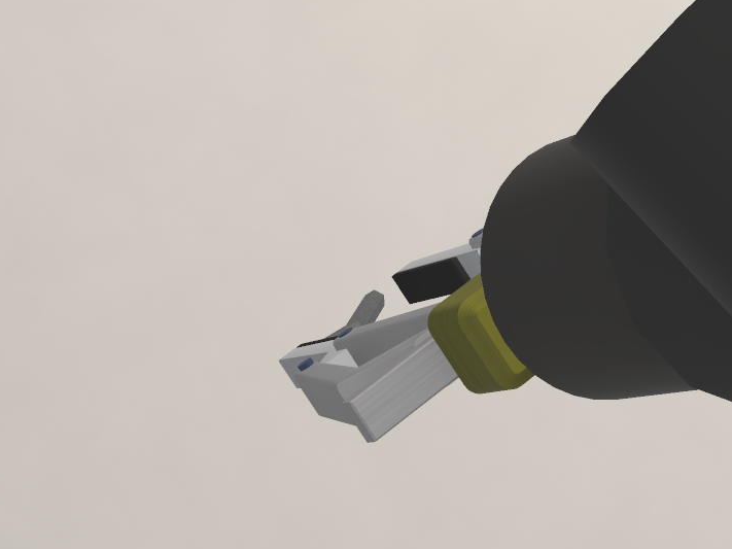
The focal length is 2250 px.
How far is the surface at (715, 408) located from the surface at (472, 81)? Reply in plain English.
approx 290 millimeters
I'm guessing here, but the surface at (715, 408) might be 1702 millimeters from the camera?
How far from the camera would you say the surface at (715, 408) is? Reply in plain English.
I'd estimate 1584 millimeters.
